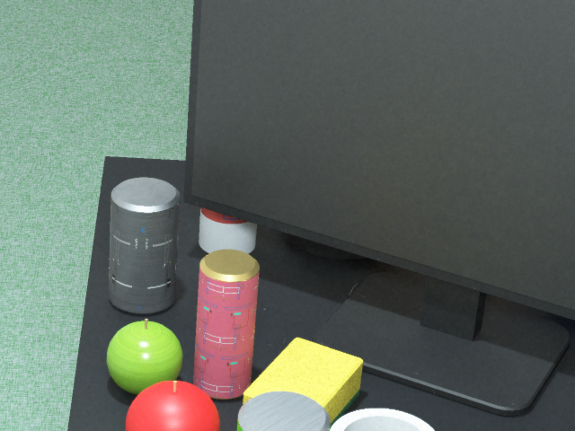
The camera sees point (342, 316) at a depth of 1.7m.
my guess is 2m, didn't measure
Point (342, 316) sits 1.7m from the camera.
